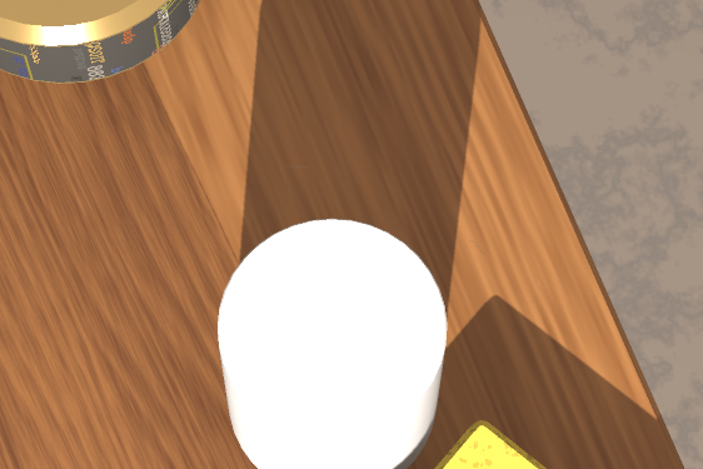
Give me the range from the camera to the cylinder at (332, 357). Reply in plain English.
I'd estimate 616 mm.
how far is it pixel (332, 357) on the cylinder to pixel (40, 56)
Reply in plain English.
Straight line: 139 mm.
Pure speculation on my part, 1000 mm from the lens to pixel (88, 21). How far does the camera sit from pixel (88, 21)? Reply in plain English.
Roughly 682 mm from the viewpoint.
